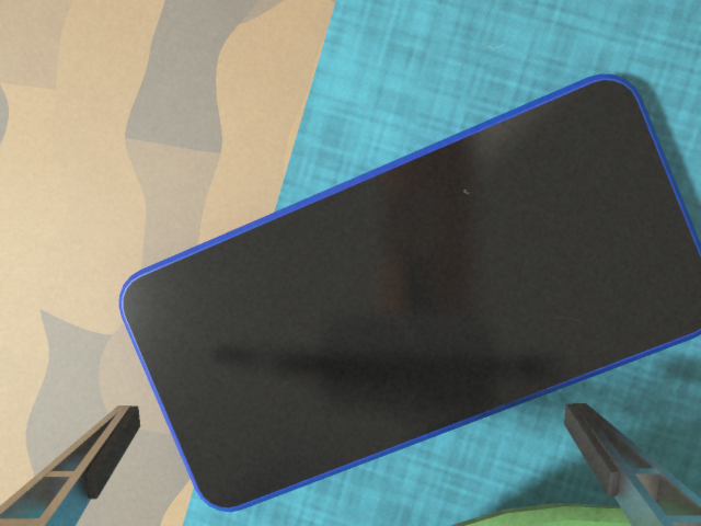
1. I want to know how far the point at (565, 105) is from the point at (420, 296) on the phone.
Around 2.4 inches, point to point.
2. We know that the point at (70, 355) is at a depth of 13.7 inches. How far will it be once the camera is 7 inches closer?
It works out to 6.7 inches.
